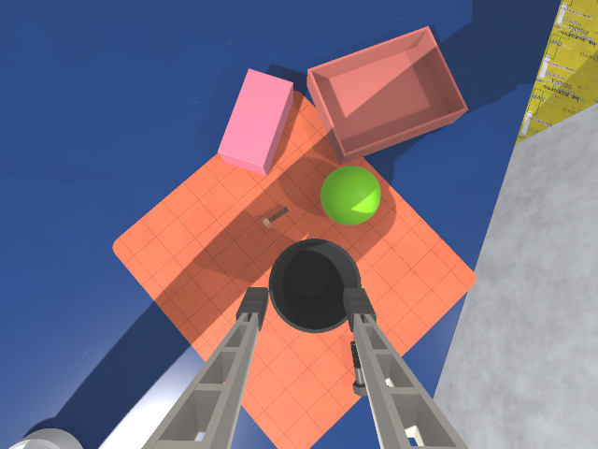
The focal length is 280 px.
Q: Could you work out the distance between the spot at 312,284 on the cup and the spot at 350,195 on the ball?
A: approx 11.9 cm
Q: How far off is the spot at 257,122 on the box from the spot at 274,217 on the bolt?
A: I'd say 11.2 cm.
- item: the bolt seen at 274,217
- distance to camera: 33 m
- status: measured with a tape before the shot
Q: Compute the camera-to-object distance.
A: I think there's been a mix-up: it looks like 33.4 cm, not 33 m.
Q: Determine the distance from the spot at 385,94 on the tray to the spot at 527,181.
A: The distance is about 69.2 cm.
